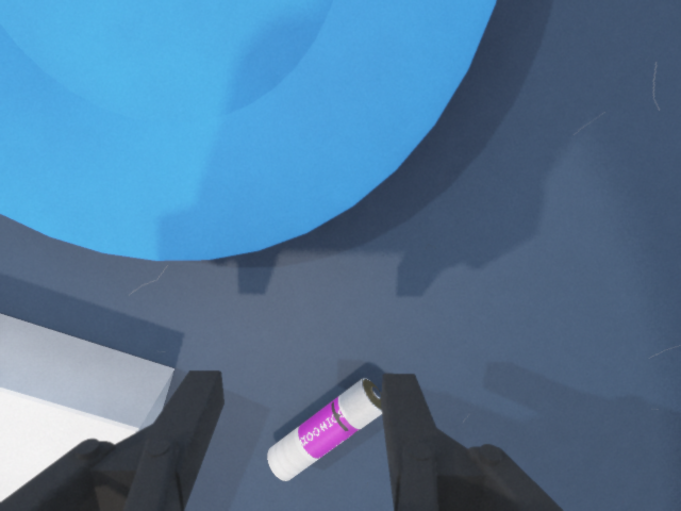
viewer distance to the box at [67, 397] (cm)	13.8
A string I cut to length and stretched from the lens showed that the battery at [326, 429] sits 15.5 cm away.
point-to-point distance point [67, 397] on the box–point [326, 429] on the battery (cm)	8.3
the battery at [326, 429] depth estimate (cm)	15.5
